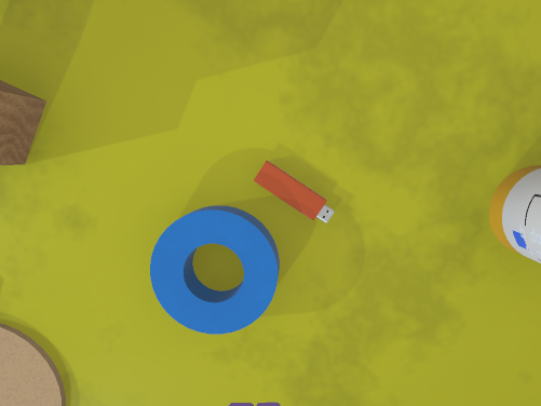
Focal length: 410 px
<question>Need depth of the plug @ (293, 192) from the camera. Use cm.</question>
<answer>around 21.9 centimetres</answer>
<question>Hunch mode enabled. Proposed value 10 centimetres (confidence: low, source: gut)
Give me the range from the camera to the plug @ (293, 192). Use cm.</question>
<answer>around 21.9 centimetres</answer>
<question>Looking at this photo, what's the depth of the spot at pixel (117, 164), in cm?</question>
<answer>around 23.1 centimetres</answer>
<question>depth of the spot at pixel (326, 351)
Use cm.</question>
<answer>around 23.5 centimetres</answer>
